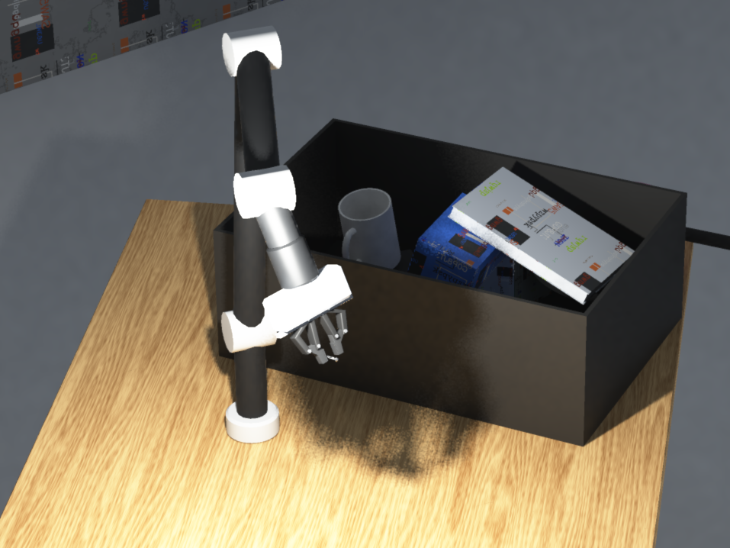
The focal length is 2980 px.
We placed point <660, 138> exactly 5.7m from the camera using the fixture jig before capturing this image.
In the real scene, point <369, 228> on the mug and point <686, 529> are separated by 1.1m, point to point.
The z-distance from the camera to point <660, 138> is 5.7m.
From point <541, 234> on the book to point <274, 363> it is 0.4m.
